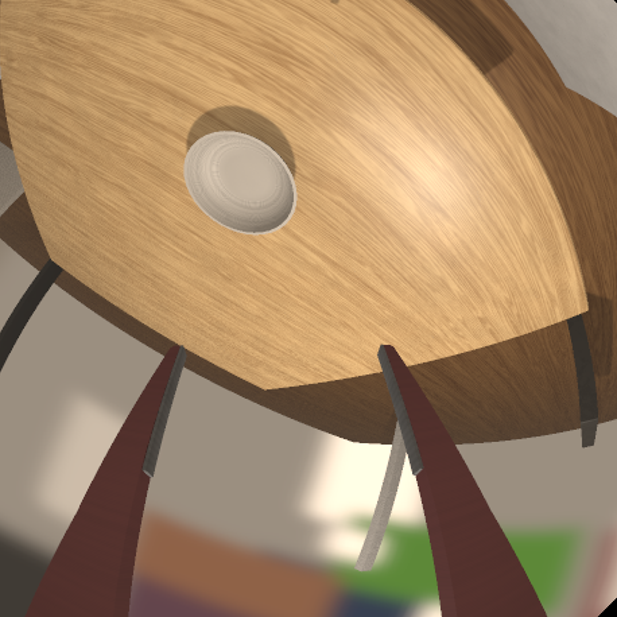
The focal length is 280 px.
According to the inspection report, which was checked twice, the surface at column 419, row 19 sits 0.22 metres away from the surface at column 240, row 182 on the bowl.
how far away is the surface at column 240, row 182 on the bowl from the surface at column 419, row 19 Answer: 0.22 metres
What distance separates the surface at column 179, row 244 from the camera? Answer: 0.374 metres
